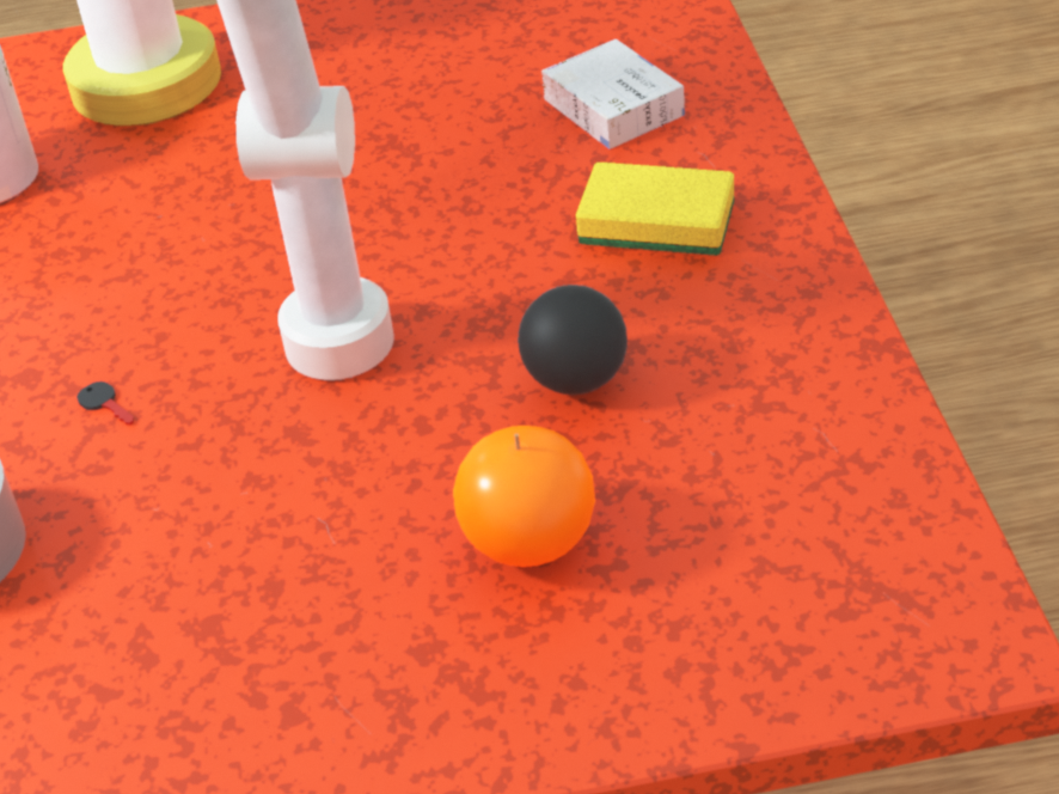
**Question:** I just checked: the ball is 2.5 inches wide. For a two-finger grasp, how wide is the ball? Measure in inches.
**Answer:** 2.5 inches.

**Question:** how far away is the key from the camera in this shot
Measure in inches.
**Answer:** Around 43 inches.

